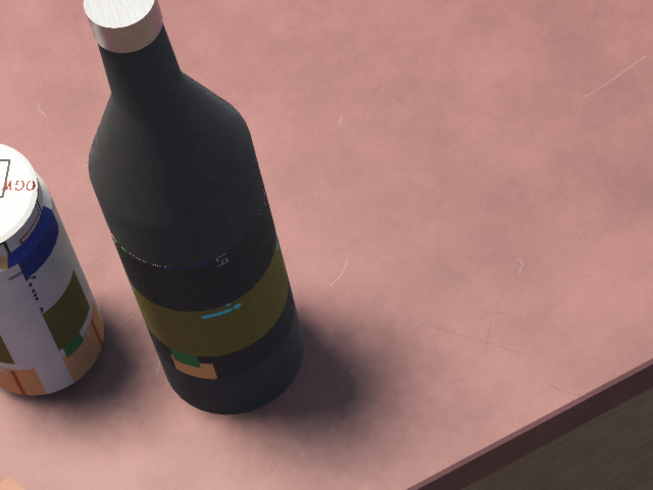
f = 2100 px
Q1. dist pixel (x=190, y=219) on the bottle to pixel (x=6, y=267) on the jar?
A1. 11.6 cm

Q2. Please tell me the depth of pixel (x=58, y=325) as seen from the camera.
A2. 106.1 cm

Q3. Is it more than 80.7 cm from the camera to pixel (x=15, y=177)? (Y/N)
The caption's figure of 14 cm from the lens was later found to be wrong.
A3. Y

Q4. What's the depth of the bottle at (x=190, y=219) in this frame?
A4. 93.4 cm

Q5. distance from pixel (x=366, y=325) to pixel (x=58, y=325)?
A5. 16.5 cm

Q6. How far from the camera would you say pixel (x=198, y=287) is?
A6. 98.2 cm

